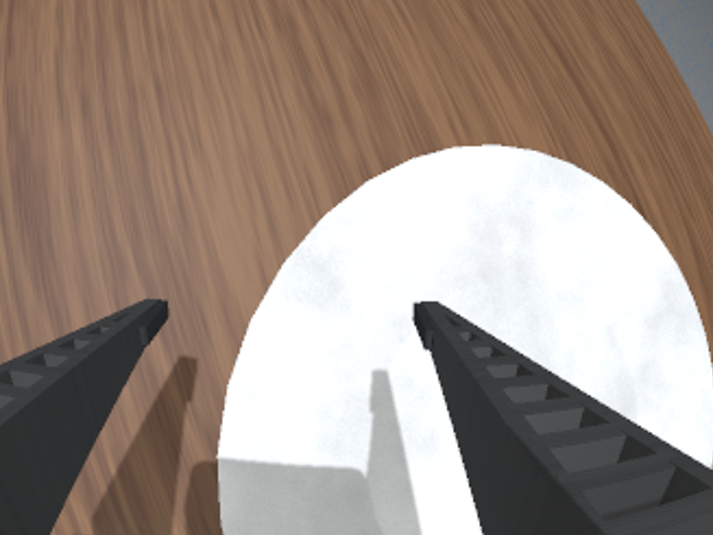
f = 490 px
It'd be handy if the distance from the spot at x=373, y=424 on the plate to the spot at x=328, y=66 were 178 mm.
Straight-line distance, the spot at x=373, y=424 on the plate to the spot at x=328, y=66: 156 mm.
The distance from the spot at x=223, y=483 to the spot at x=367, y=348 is 70 mm.
